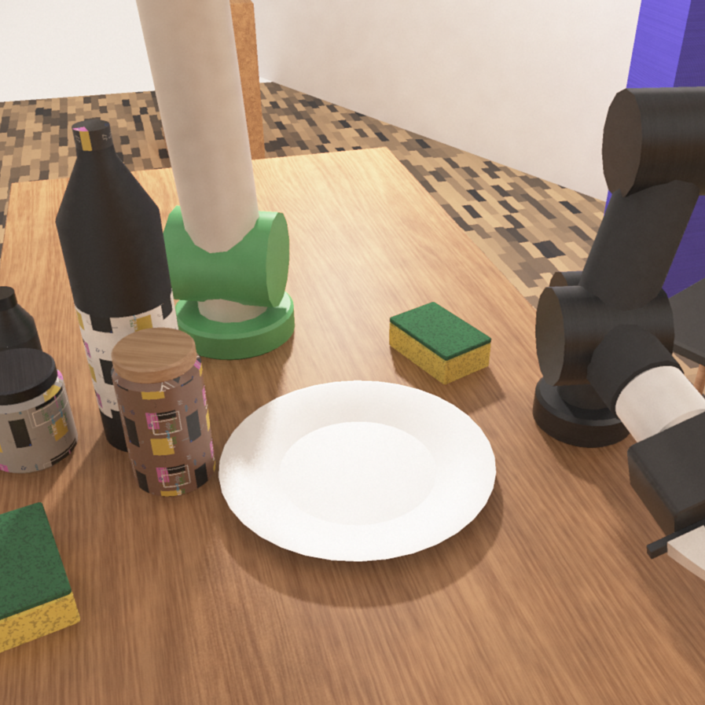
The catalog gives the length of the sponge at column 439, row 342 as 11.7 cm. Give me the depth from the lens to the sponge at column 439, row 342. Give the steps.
Real span = 11.7 cm (given)
Edges: (397, 314), (480, 369)
Span in pixels = √((480 − 397)² + (369 − 314)²) = 100 px
Focal length ≈ 830 px
Depth = focal length × real span ÷ span in pixels = 830 × 11.7 ÷ 100 = 97.1 cm
